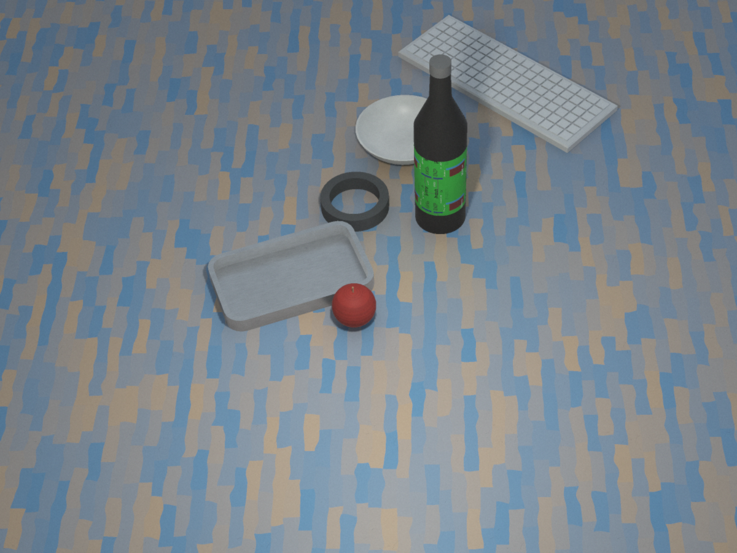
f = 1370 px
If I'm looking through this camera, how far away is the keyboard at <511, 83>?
about 224 cm
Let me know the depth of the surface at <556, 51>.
about 231 cm
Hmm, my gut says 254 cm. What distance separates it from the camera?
about 231 cm
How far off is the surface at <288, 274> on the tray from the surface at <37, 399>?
about 40 cm
